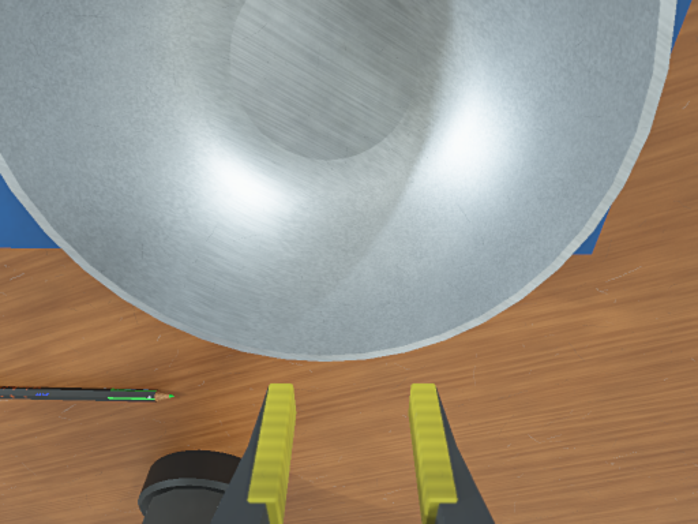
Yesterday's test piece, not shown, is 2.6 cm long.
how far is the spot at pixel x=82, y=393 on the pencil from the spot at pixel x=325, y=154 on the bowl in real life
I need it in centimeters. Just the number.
20.6

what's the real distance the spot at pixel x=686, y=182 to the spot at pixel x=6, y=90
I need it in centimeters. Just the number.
22.8

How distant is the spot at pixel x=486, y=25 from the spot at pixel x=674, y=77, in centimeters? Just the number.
7.6

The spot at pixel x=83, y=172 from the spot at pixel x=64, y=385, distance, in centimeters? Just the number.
18.7

